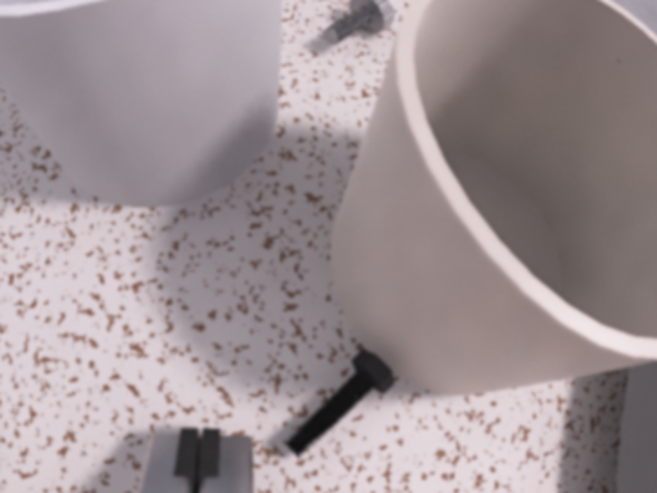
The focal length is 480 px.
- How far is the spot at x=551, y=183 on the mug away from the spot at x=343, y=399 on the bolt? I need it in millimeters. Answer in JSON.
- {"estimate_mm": 102}
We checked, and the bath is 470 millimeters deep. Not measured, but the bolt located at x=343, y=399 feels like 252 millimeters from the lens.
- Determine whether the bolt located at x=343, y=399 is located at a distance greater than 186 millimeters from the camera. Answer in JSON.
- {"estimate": false}
